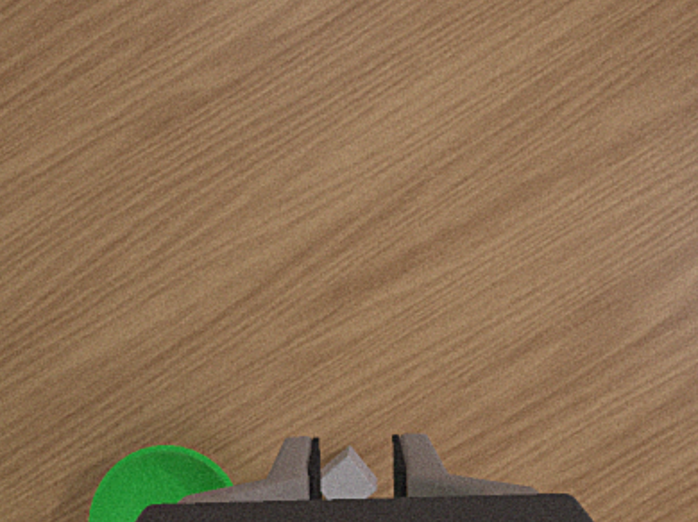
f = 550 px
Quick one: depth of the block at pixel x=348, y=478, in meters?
The depth is 0.266 m.

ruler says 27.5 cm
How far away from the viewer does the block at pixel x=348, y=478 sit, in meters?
It's 0.275 m.

